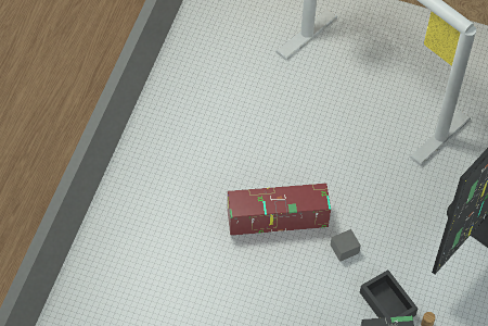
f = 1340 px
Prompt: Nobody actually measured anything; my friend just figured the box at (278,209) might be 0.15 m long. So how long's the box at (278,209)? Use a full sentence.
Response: Along its longest axis, the box at (278,209) measures 0.2 m.

